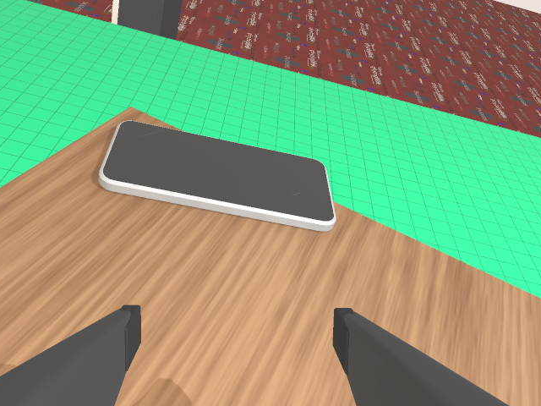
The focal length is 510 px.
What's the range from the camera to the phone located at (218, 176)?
About 312 mm from the camera.
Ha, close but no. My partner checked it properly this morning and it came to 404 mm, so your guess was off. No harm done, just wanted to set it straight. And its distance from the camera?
Using the given value, 404 mm.
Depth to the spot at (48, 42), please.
Depth: 522 mm.
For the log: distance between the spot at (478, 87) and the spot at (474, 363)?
3350 mm
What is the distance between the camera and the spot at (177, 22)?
It's 1906 mm away.
